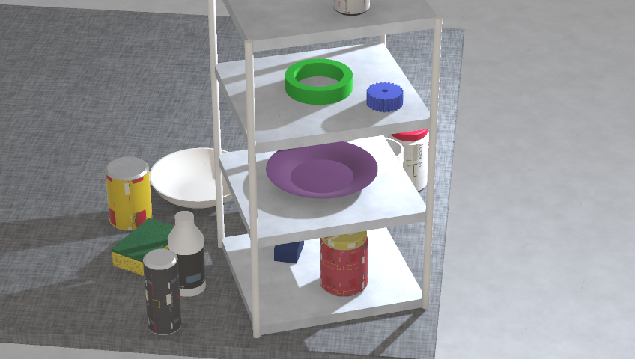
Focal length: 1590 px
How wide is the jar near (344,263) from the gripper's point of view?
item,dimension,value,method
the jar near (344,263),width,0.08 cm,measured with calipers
0.08 cm can't be right. It looks like about 0.08 metres.
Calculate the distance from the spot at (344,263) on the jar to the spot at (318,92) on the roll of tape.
They're about 0.29 metres apart.
